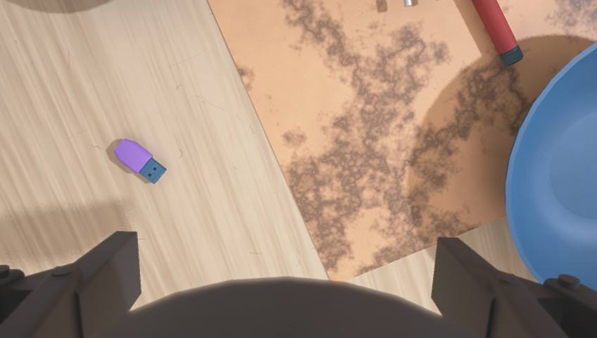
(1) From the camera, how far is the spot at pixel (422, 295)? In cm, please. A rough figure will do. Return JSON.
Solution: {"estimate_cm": 29}
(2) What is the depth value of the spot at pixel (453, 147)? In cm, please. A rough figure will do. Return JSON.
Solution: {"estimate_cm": 27}
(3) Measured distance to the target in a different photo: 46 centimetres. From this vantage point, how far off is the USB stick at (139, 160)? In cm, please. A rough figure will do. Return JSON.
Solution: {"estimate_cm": 25}
